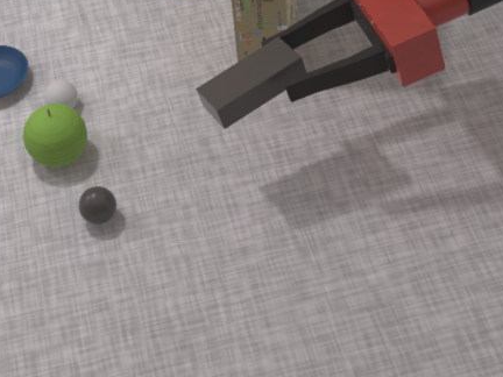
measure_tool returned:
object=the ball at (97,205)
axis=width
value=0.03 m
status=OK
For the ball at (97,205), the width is 0.03 m.
